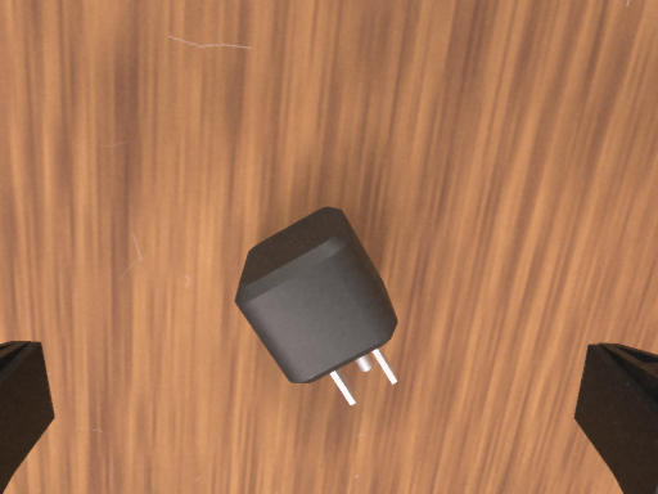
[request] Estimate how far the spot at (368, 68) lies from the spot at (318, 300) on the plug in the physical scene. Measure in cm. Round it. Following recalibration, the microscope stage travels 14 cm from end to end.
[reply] 6 cm.
